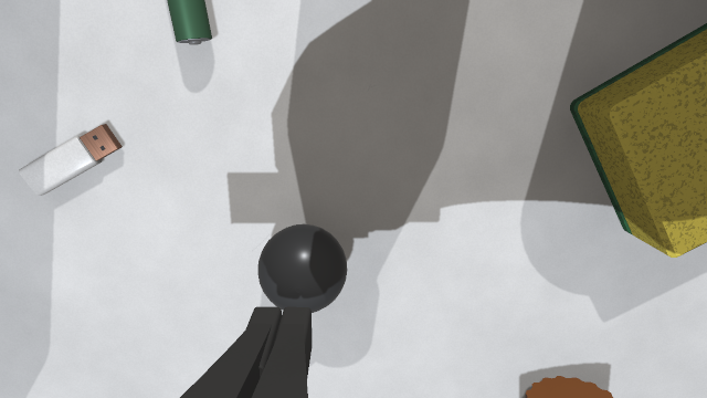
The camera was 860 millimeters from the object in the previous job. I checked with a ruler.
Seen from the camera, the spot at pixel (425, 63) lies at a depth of 185 millimeters.
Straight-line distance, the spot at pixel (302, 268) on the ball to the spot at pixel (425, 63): 103 millimeters.
